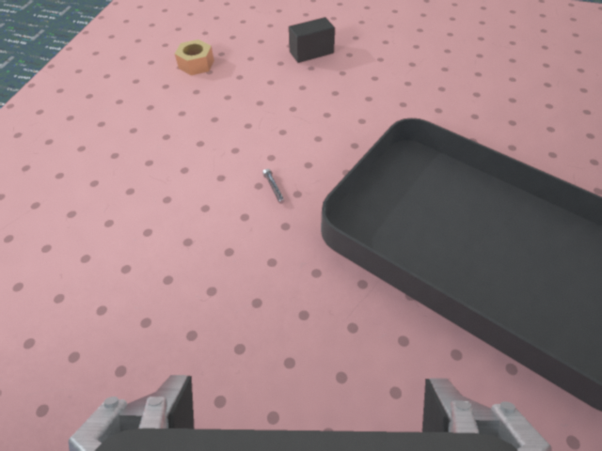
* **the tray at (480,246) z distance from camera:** 0.369 meters
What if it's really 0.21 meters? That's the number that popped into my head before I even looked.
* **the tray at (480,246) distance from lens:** 0.369 meters
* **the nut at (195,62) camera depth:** 0.506 meters
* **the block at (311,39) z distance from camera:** 0.511 meters
